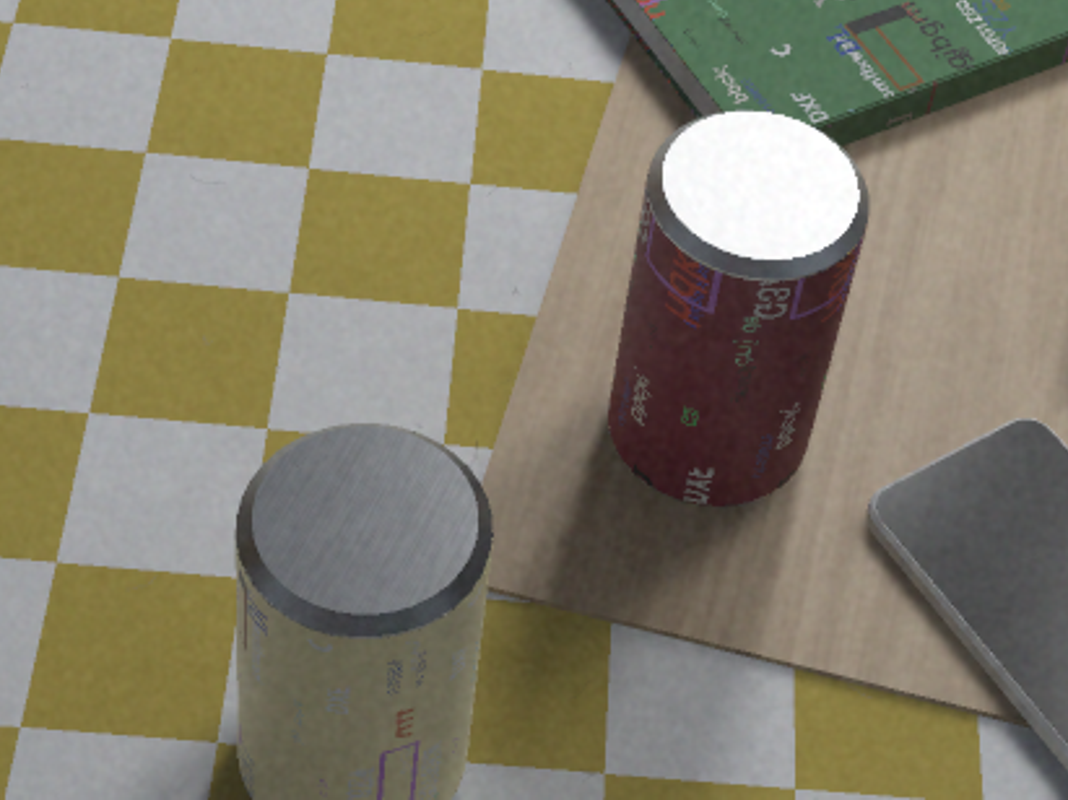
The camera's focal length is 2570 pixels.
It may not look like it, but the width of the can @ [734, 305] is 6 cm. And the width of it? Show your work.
True span = 6.0 cm (your figure)
Answer: 6.0 cm
